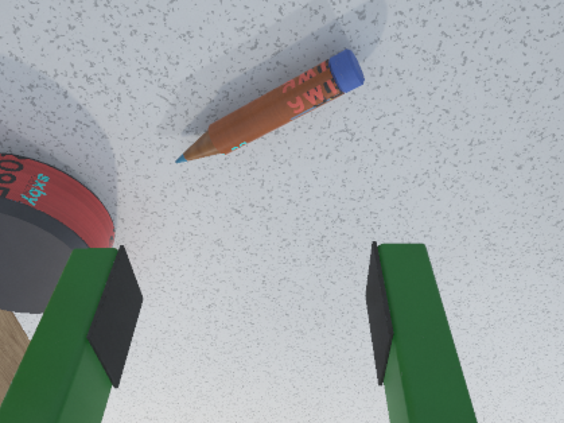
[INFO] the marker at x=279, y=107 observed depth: 18.3 cm
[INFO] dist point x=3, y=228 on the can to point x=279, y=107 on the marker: 12.7 cm
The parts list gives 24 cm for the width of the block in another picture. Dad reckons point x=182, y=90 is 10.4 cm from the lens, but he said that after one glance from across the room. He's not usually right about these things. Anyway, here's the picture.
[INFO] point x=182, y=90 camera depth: 19.4 cm
